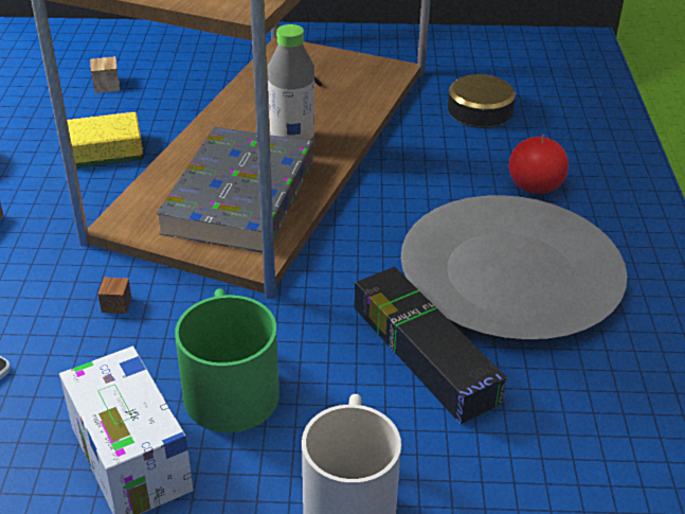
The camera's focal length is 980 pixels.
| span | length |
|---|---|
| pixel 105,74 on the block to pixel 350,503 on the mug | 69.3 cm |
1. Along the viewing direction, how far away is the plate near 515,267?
Around 91.7 cm
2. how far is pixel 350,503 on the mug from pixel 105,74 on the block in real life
69.3 cm
